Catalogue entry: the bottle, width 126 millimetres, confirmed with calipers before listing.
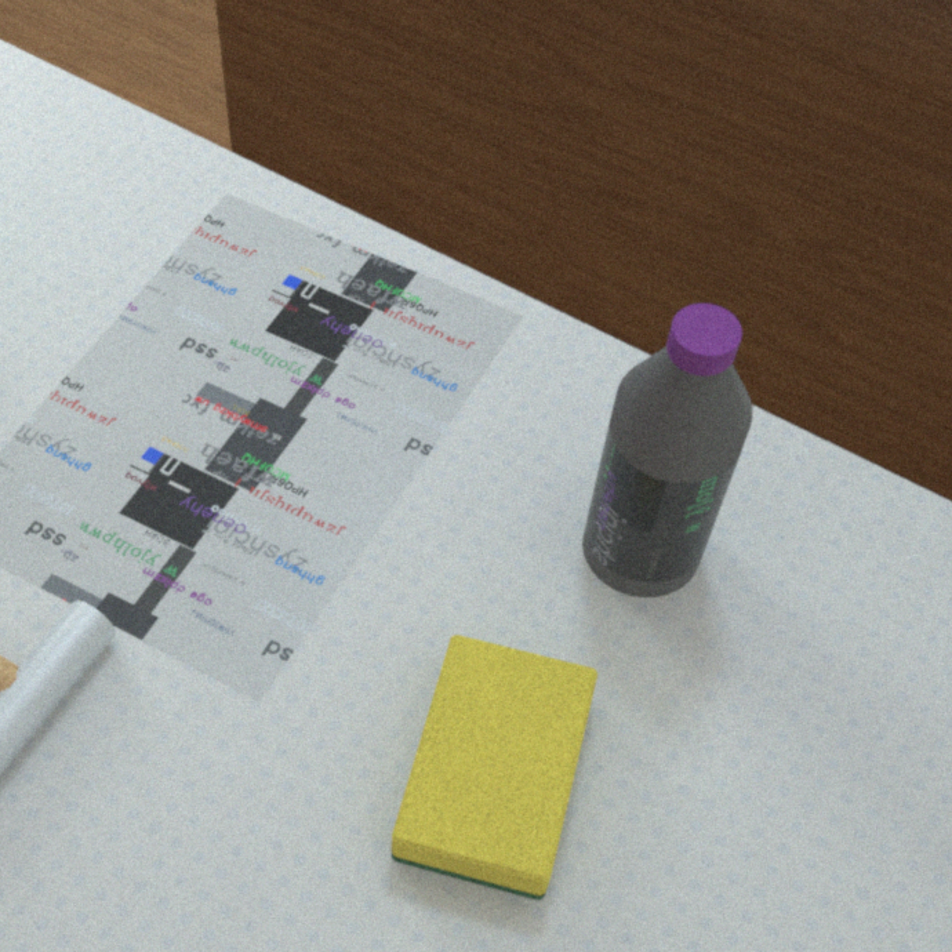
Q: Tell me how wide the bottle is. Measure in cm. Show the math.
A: True span = 12.6 cm (given)
So the width is 12.6 cm.
